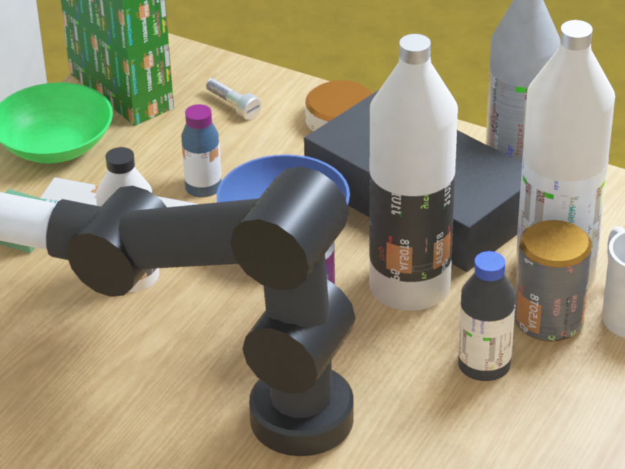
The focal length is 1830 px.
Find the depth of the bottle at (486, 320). 181 centimetres
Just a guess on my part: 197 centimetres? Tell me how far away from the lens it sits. 181 centimetres
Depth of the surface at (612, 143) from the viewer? 358 centimetres
